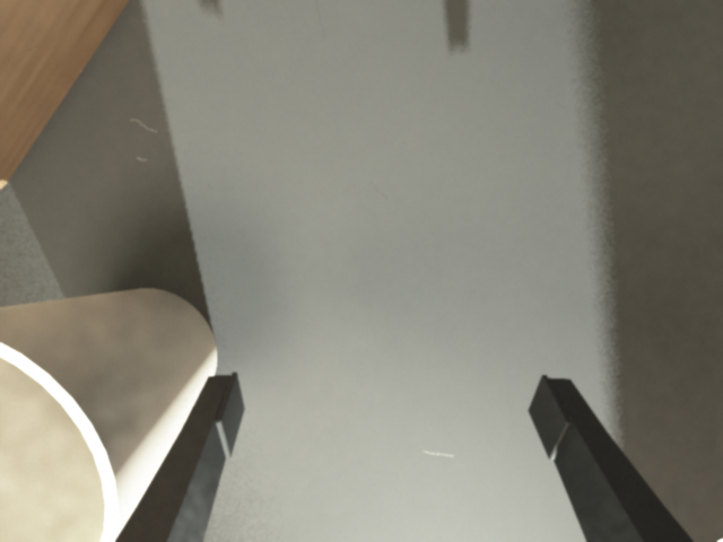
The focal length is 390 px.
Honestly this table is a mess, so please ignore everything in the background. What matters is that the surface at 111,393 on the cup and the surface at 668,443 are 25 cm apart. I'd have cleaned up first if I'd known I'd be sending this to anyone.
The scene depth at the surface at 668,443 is 20 cm.
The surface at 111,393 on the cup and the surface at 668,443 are 25 cm apart.
